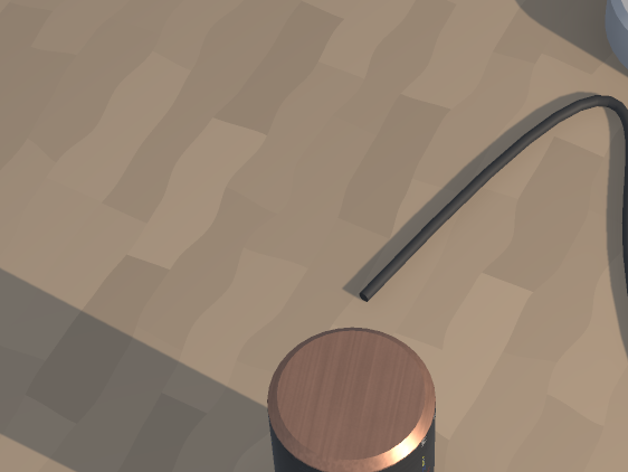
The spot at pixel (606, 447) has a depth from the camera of 89.4 cm.
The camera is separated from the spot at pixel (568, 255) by 95.4 cm.
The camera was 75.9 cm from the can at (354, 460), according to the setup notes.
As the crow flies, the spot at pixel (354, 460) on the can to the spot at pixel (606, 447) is 17.9 cm.
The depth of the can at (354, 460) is 75.9 cm.
